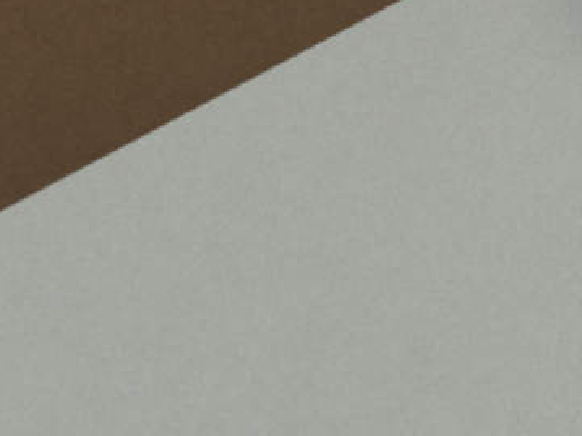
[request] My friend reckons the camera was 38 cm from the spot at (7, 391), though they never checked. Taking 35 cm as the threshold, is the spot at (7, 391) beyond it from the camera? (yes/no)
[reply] No
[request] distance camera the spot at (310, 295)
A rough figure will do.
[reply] 31 cm
